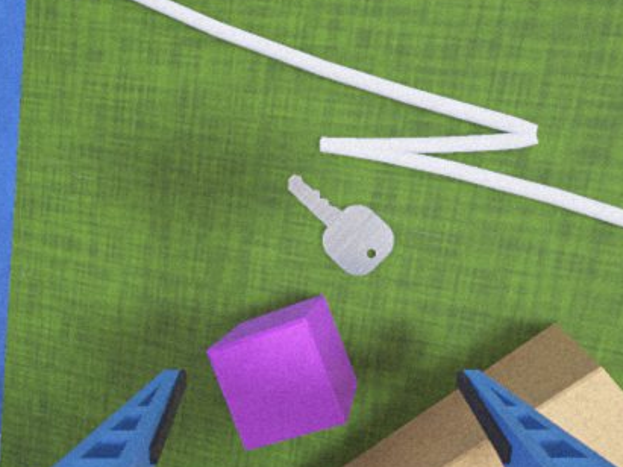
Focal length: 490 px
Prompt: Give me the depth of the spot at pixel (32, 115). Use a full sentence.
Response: Seen from the camera, the spot at pixel (32, 115) lies at a depth of 9.3 in.

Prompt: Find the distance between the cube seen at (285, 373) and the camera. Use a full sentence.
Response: The depth of the cube seen at (285, 373) is 7 in.

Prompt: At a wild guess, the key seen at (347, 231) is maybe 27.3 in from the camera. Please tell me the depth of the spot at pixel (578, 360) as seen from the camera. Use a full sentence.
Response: The camera is separated from the spot at pixel (578, 360) by 6.4 in.

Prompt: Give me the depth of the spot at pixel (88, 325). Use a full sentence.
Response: The depth of the spot at pixel (88, 325) is 9.5 in.

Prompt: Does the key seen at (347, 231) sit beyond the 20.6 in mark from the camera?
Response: No

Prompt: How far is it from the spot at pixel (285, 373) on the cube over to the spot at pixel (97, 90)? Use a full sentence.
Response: Going straight from the spot at pixel (285, 373) on the cube to the spot at pixel (97, 90) covers 6.1 in.

